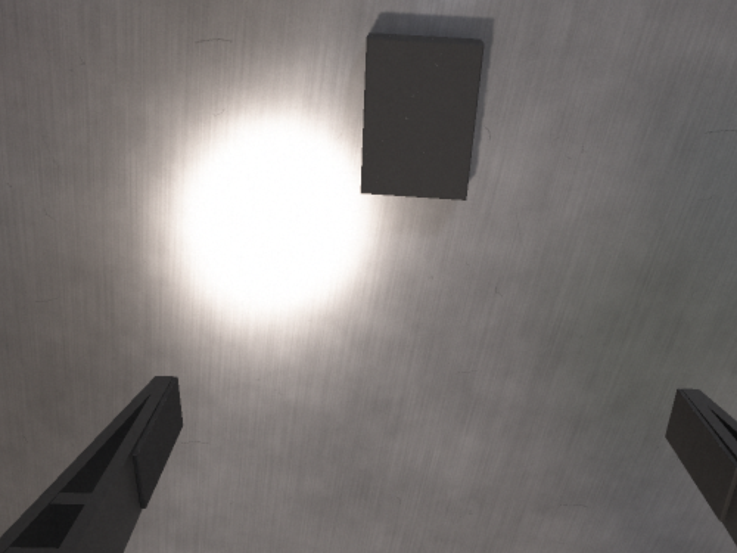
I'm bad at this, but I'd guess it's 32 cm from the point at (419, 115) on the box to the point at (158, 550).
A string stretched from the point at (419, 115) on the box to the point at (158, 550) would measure 37 cm.
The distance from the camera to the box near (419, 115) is 30 cm.
